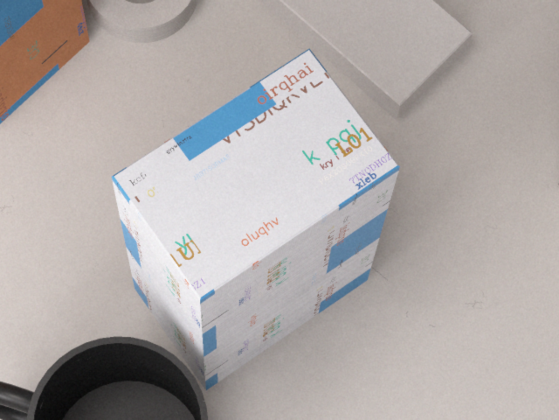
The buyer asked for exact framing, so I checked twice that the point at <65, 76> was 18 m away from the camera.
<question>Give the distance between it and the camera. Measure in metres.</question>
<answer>I think there's been a mix-up: it looks like 0.876 m, not 18 m.</answer>
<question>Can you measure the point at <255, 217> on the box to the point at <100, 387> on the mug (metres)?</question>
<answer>Around 0.187 m</answer>
